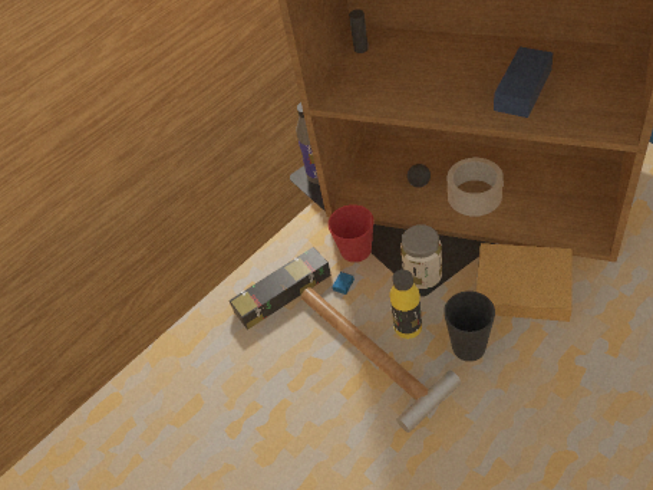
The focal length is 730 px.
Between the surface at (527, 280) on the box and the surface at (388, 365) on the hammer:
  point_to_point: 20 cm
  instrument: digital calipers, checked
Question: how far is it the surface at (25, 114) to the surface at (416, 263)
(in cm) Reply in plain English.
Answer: Between the surface at (25, 114) and the surface at (416, 263), the distance is 52.6 cm.

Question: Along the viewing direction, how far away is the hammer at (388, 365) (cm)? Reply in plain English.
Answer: Along the camera's viewing axis, the hammer at (388, 365) is 85 cm out.

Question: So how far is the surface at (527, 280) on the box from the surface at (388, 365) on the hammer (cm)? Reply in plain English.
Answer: In the real scene, the surface at (527, 280) on the box and the surface at (388, 365) on the hammer are separated by 20 cm, point to point.

